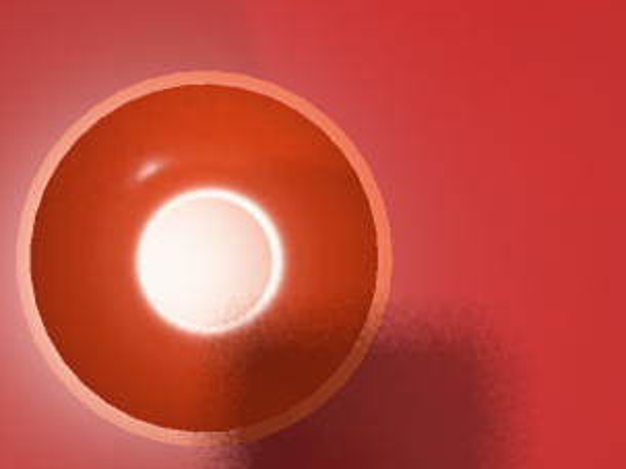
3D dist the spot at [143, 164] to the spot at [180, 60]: 30 mm
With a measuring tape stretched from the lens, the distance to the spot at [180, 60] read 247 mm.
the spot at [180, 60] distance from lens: 247 mm
